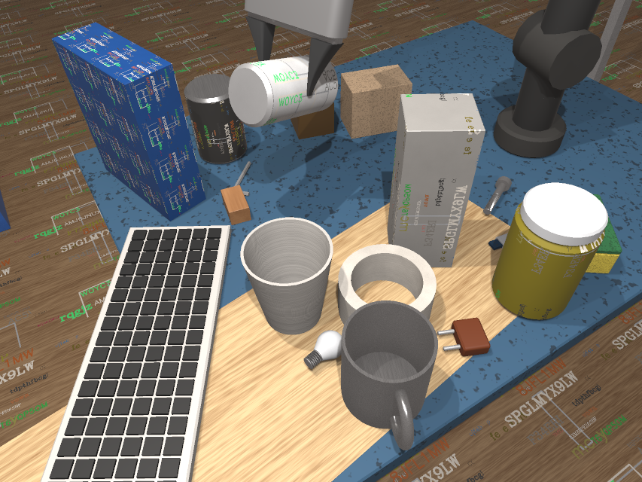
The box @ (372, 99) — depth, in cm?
The camera is 75.3cm from the box @ (372, 99).
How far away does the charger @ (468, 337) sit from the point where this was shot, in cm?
Looks like 52.6cm.
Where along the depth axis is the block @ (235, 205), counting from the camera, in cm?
66.2cm or so.
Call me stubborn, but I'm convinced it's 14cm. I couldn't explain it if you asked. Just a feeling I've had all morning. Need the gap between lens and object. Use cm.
Its depth is about 66.2cm.
